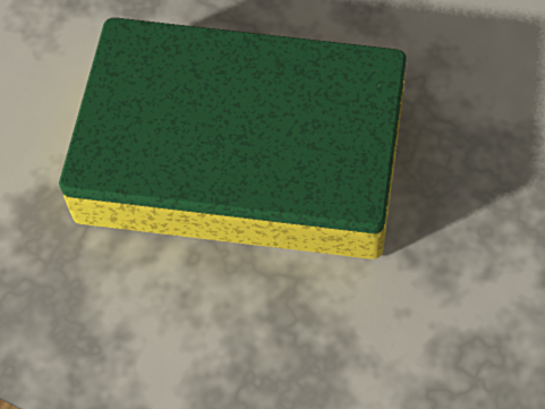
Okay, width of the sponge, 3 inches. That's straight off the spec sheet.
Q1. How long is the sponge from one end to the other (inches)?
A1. 4.4 inches

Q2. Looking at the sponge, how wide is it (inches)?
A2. 3 inches

